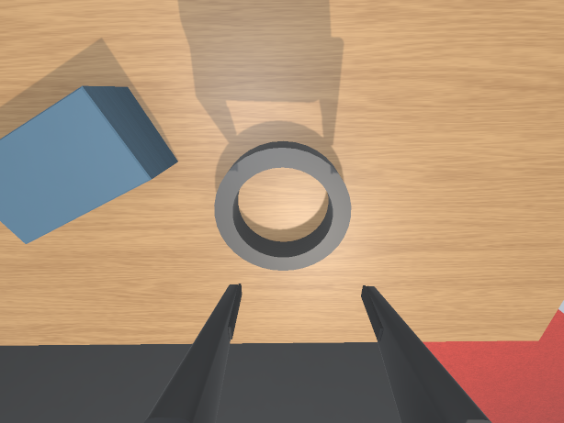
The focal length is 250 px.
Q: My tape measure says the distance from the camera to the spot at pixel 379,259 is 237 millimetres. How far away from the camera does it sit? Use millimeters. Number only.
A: 237
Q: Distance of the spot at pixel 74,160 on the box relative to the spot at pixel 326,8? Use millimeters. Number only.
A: 180
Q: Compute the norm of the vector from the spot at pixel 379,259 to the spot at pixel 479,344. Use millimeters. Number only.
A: 1665
